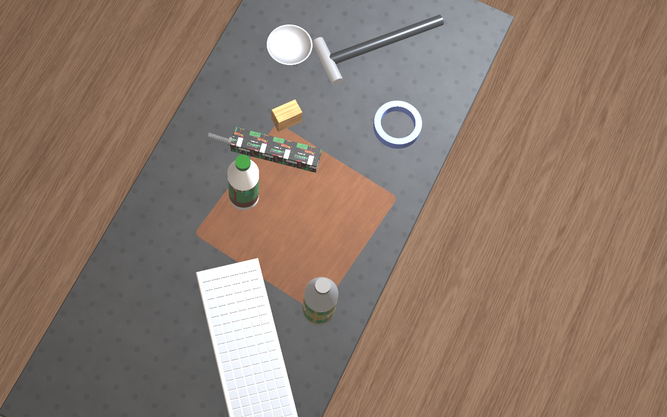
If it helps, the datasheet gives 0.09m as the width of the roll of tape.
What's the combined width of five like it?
Going by the figure you gave, it's 0.45m.
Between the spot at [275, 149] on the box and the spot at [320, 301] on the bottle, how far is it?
I get 0.34m.
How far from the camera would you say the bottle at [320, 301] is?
The camera is 1.91m from the bottle at [320, 301].
